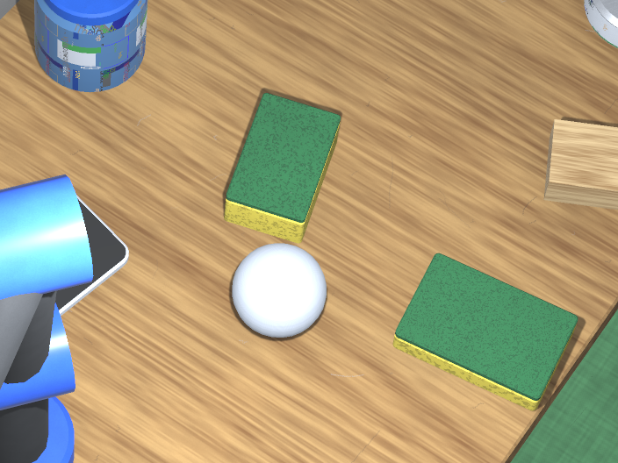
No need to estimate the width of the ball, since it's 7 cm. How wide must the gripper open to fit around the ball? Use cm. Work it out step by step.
Real span = 7.0 cm (given)
No estimate is needed, so the answer is 7.0 cm.
